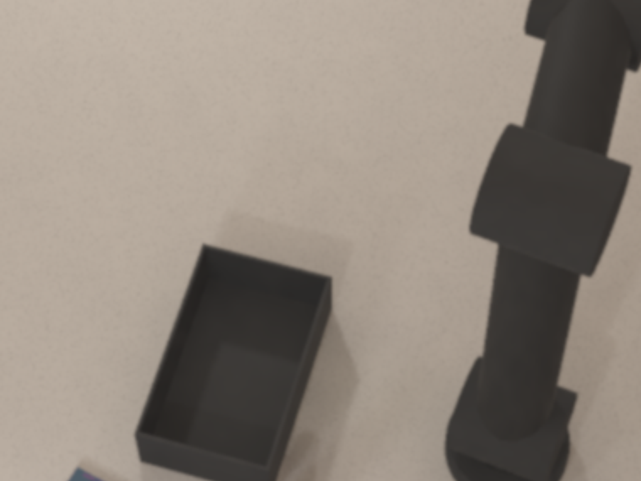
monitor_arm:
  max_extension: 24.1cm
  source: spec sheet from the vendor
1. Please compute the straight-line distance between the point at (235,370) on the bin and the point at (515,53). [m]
About 0.56 meters
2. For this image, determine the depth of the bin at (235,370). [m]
About 2.58 meters
